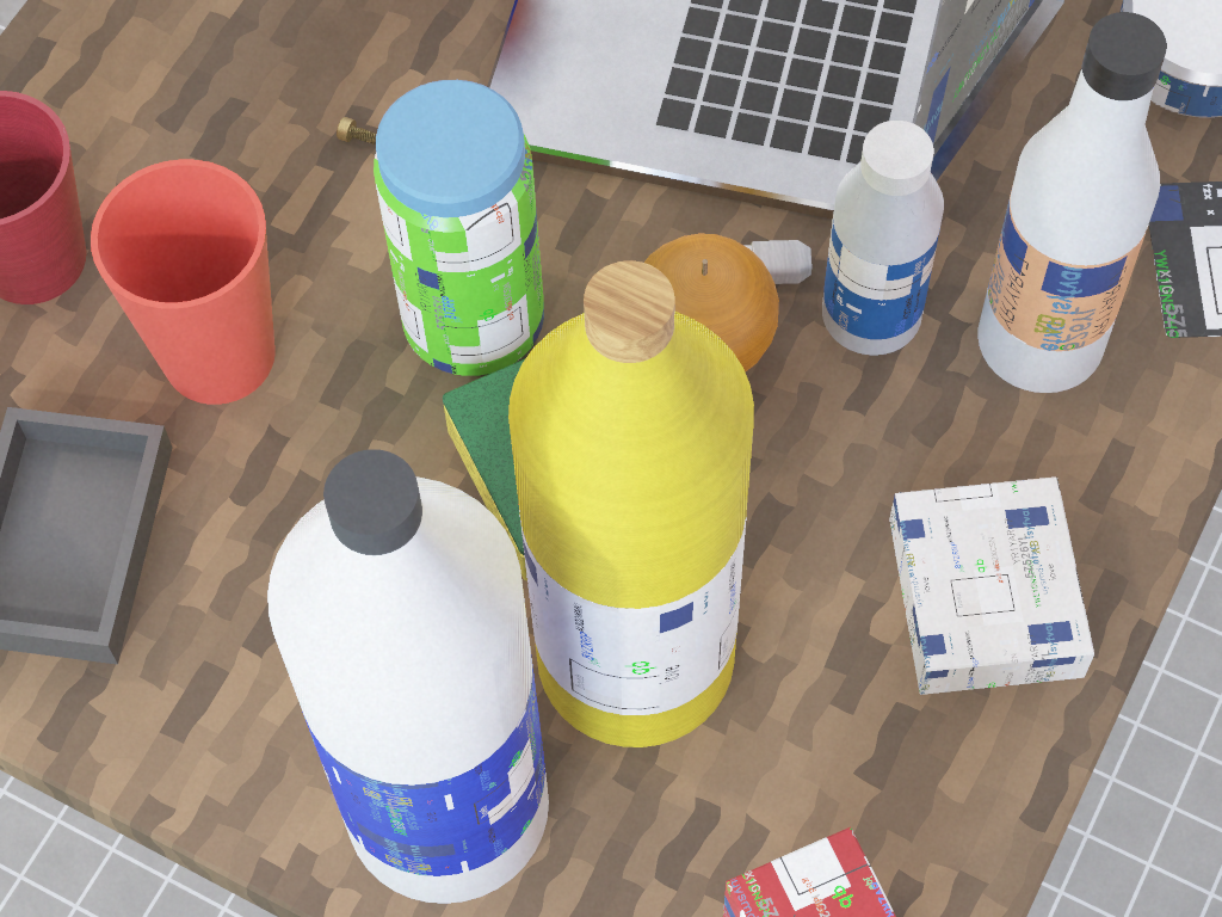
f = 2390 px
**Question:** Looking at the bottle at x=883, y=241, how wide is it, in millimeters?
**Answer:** 46

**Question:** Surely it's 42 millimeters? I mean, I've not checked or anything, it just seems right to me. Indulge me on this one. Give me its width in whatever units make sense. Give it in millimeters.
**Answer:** 46

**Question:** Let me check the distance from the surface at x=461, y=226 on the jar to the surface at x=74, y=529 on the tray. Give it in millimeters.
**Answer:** 239

